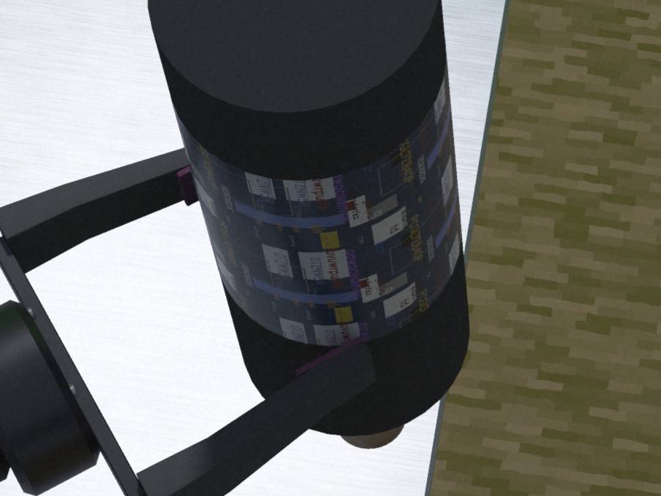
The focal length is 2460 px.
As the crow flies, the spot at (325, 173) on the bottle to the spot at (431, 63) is 5 cm.
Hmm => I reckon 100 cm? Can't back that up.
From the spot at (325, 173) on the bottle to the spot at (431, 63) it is 5 cm.
